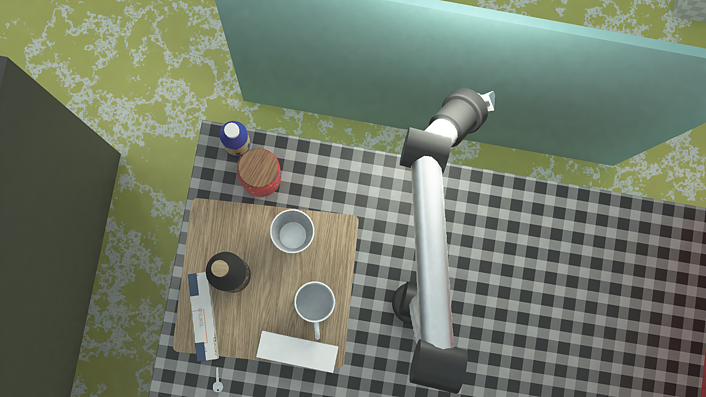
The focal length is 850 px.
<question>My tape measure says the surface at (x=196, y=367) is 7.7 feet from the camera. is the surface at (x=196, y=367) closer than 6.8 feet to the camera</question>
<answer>No</answer>
